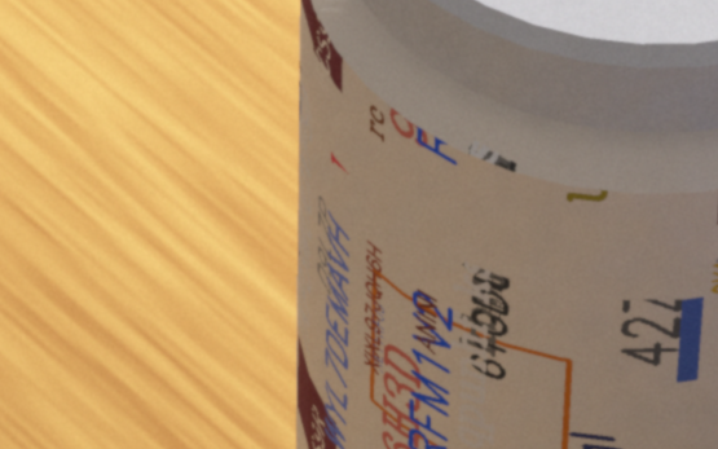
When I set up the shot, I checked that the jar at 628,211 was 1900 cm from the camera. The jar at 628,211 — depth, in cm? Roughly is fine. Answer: That 1900 cm doesn't fit this picture. I'd estimate 83 cm.
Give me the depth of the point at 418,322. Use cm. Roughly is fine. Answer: 86 cm
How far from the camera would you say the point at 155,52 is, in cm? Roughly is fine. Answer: 102 cm
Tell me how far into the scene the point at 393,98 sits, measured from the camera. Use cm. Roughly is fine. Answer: 84 cm
